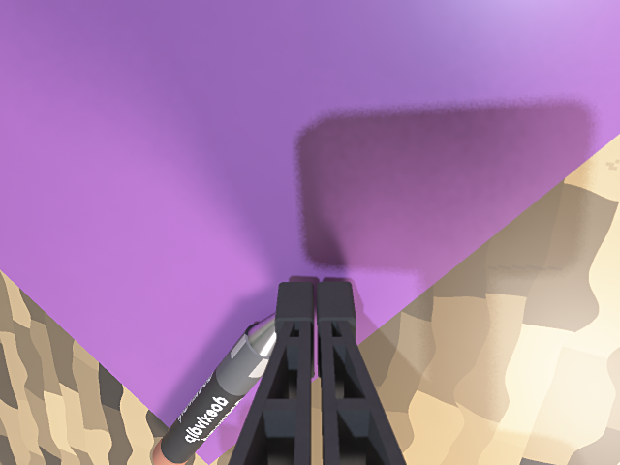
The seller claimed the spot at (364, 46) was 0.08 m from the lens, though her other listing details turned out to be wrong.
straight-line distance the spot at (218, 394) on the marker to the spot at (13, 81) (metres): 0.12
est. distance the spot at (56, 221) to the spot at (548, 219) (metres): 0.15
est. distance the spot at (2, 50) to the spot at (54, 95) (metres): 0.02
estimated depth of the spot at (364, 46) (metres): 0.1
